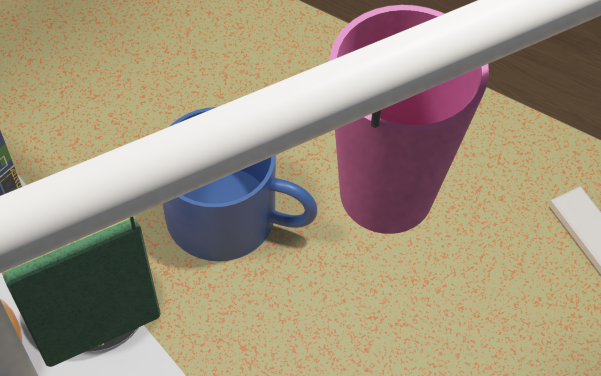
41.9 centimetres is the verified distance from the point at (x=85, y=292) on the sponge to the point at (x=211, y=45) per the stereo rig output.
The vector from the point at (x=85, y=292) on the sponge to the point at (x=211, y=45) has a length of 41.9 centimetres.
